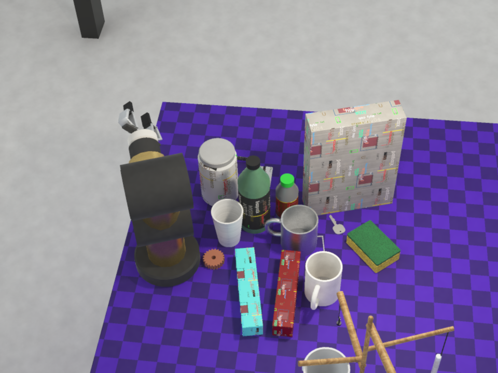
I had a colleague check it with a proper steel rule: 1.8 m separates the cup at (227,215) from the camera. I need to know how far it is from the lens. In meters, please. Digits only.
1.8

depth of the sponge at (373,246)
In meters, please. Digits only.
1.8

